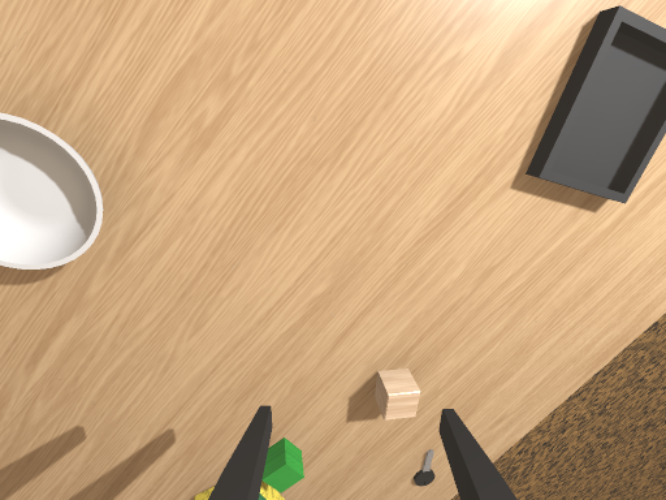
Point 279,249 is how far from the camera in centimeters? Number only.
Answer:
24
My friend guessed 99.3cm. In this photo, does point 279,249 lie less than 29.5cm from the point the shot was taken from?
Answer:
Yes.
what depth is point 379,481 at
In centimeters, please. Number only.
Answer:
35.8
